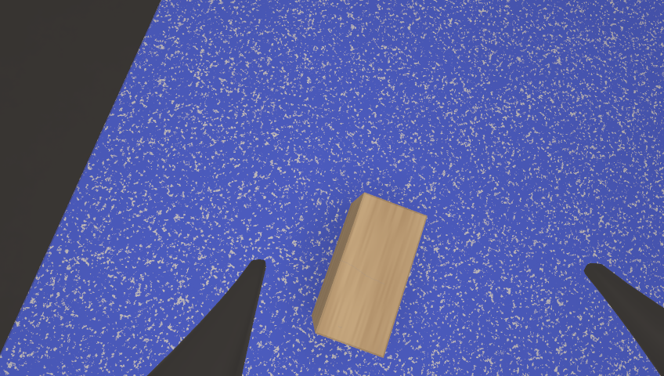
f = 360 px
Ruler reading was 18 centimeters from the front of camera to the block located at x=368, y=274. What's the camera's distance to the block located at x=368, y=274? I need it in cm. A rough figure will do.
18 centimeters.
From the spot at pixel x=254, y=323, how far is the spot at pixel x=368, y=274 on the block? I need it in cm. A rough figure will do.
About 9 centimeters.
